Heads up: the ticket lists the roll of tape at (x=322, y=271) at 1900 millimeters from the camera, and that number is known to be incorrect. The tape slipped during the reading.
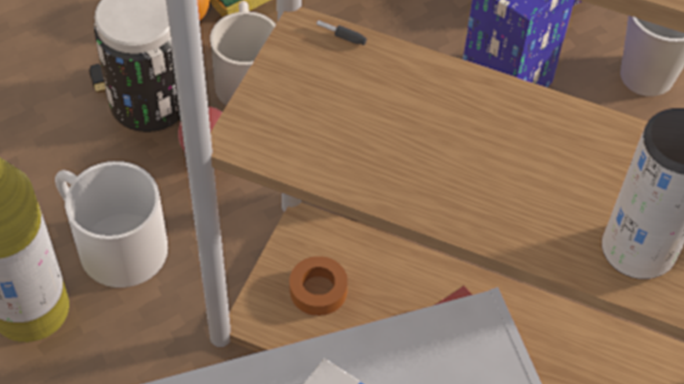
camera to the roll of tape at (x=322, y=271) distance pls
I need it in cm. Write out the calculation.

Physical span ≈ 5.4 cm
Edges: (290, 285), (347, 285)
Span in pixels = 347 - 290 = 57 px
Focal length ≈ 1250 px
Distance = focal length × physical span / span in pixels = 1250 × 5.4 / 57 = 118.4 cm
